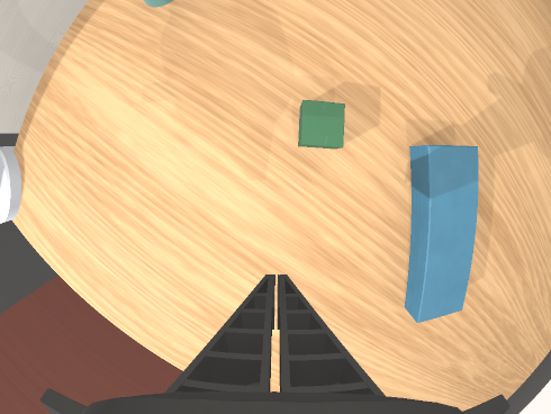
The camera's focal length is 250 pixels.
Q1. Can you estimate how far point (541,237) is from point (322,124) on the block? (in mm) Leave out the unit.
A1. 307

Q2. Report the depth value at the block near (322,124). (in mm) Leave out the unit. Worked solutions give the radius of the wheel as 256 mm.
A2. 149

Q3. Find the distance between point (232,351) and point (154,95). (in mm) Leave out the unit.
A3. 183

